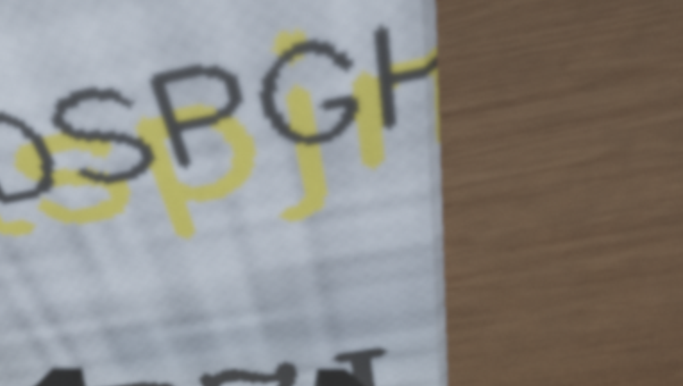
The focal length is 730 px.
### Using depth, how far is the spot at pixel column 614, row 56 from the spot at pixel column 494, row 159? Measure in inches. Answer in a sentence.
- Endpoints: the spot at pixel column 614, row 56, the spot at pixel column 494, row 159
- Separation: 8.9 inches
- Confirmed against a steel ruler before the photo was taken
I'll go with the given 8.9 inches.

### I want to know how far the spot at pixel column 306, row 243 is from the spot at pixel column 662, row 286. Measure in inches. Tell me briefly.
60.3 inches

